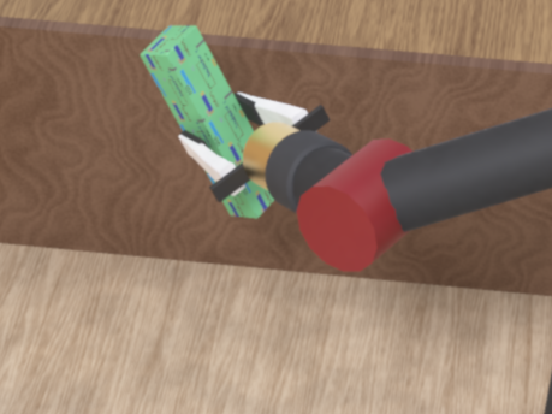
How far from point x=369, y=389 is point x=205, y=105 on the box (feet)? They're about 1.4ft apart.
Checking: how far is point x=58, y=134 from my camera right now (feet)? Somewhere near 7.6ft.
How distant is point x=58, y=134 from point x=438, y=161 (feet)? approx 2.4ft
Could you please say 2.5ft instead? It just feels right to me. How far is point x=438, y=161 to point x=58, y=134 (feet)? About 2.4ft, straight-line.
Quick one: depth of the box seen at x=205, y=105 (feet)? The box seen at x=205, y=105 sits about 6.3ft away.
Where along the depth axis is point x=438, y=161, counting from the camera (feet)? It's about 5.5ft away.
